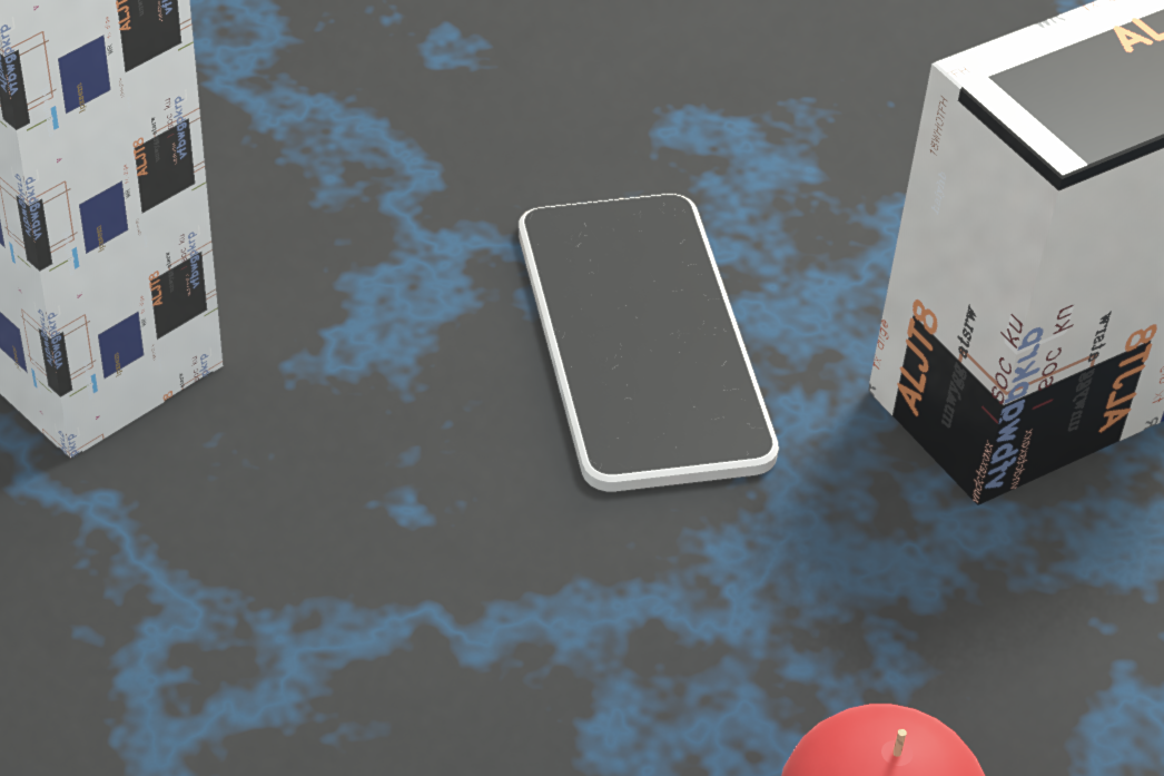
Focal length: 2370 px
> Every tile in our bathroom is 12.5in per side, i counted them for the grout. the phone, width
2.8in
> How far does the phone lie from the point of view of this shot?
34.3in
